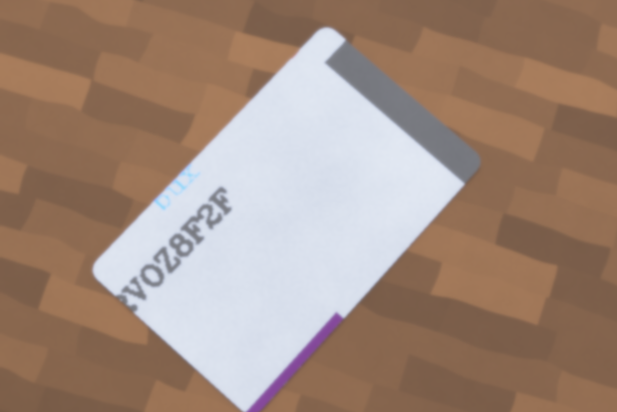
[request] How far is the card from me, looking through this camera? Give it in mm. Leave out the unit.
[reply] 285
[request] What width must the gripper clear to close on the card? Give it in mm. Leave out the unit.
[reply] 54
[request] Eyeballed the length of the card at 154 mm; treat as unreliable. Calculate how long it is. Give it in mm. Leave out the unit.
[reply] 86
